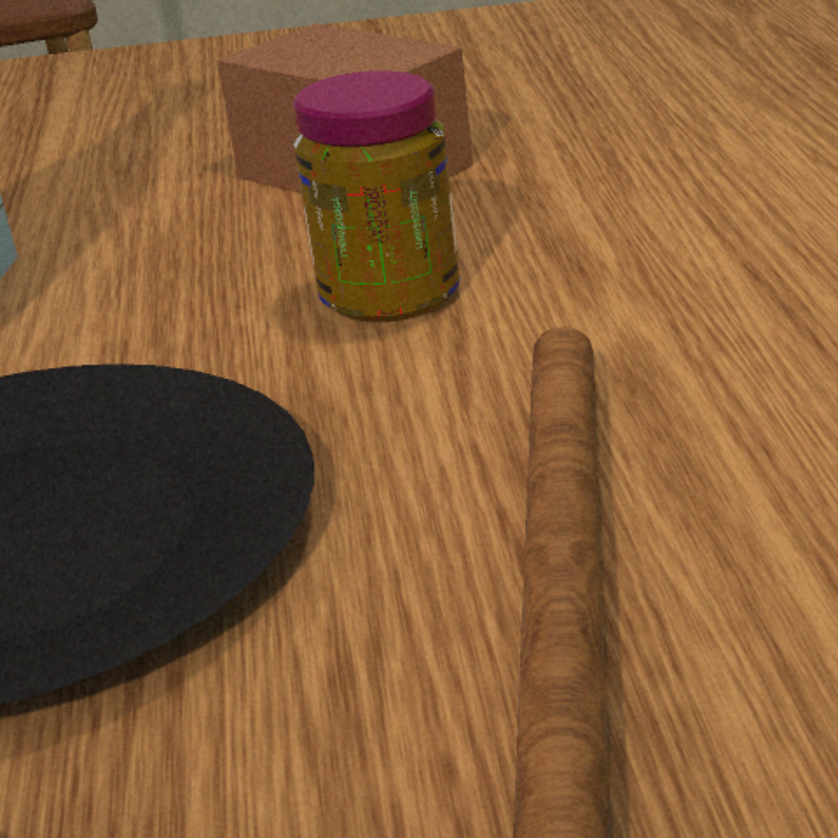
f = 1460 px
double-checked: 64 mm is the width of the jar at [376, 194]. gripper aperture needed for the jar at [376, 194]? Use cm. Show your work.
True span: about 6.4 cm (from the question)
No estimate is needed, so the answer is 6.4 cm.
